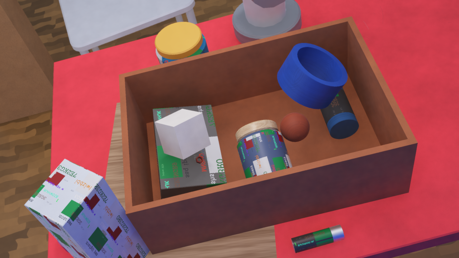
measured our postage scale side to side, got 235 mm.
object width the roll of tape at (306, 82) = 90 mm
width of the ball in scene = 42 mm
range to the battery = 703 mm
